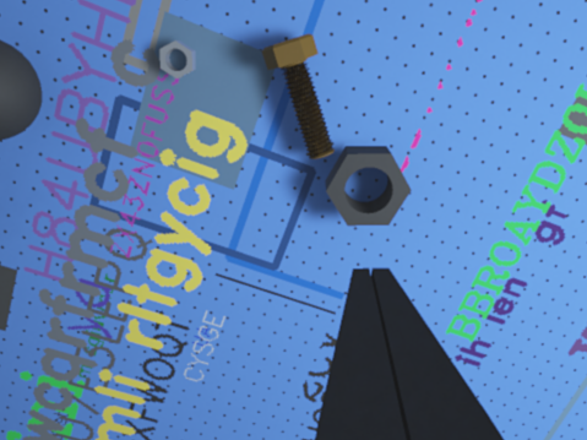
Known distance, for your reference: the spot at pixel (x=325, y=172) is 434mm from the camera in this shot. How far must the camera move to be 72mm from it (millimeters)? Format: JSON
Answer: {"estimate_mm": 362}
